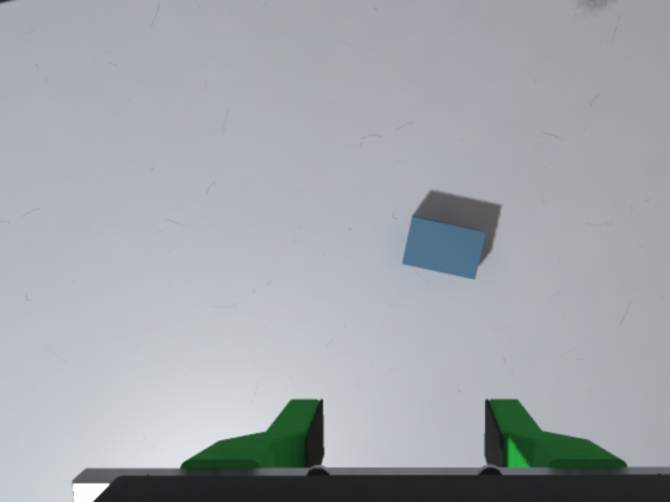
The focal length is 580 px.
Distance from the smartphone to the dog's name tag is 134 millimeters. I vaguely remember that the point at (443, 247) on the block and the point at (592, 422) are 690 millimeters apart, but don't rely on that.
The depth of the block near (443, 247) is 357 millimeters.
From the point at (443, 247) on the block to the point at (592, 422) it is 163 millimeters.
